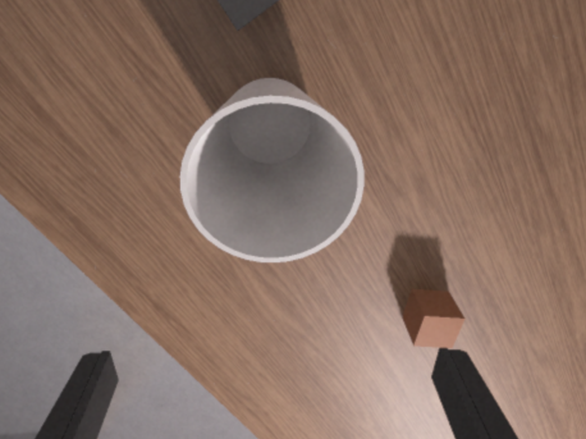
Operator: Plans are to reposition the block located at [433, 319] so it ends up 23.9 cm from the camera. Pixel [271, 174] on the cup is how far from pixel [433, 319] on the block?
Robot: 17.8 cm
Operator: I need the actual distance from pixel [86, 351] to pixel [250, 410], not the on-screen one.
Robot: Estimated: 114.8 cm.
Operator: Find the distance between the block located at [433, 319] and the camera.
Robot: The camera is 34.2 cm from the block located at [433, 319].
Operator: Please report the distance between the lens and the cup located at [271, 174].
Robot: Roughly 28.4 cm from the viewpoint.
